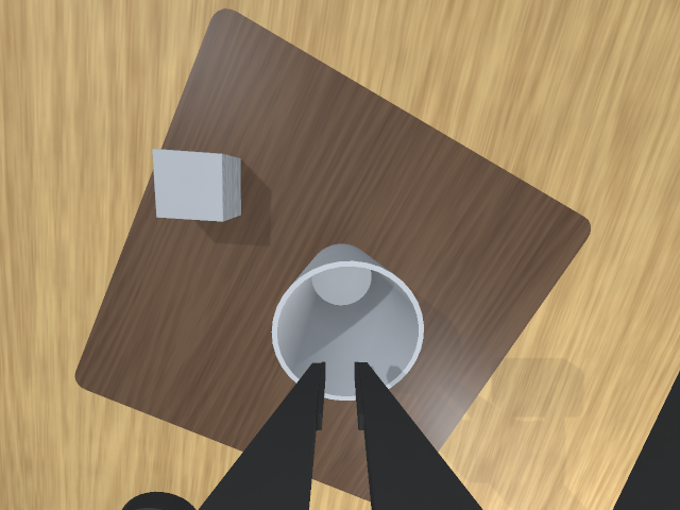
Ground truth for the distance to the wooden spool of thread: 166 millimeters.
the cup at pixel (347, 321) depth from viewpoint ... 264 millimeters
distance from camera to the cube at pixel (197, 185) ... 221 millimeters
